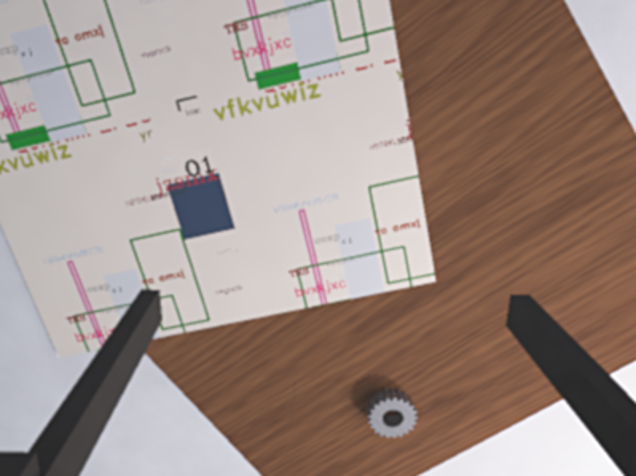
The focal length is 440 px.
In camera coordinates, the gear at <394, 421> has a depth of 265 mm.
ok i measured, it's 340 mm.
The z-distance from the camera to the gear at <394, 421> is 340 mm.
